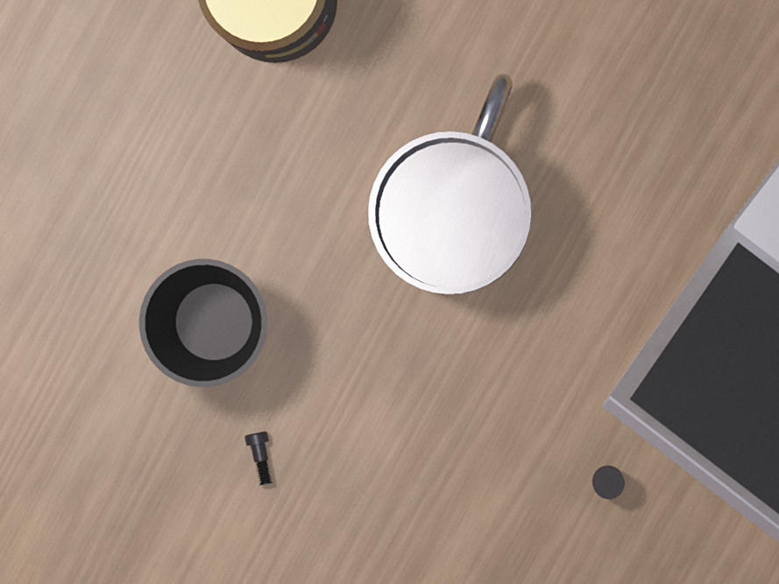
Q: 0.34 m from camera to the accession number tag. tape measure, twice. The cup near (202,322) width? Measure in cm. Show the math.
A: Depth ≈ 215.1 cm
Edges: (139, 323), (266, 323)
Size in pixels = 266 - 139 = 127 px
Focal length ≈ 4190 px
Physical size = depth * size in pixels / focal length = 215.1 * 127 / 4190 = 6.5 cm
